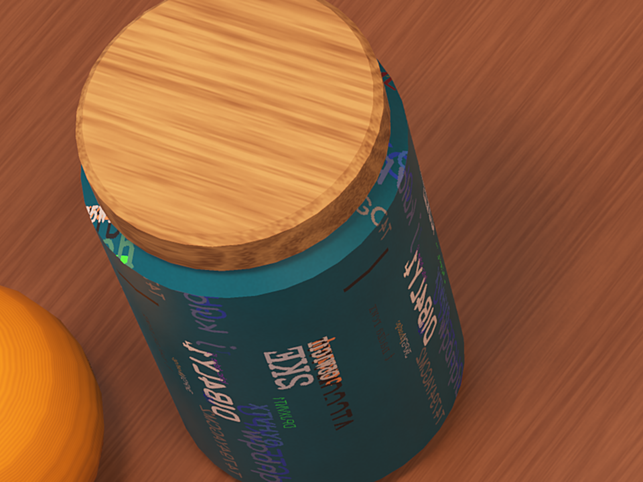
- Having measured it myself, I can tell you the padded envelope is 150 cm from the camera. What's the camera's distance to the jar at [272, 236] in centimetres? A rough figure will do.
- approximately 66 cm
